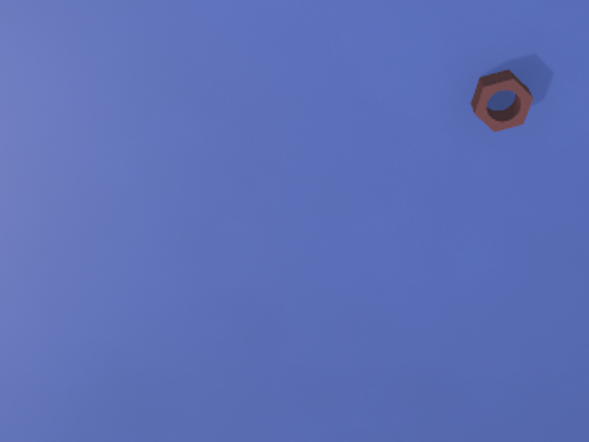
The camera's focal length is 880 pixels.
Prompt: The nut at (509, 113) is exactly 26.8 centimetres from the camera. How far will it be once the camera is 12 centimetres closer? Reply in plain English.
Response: It works out to 14.8 centimetres.

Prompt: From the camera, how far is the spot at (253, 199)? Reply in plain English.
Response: The camera depth at the spot at (253, 199) is 29.1 centimetres.

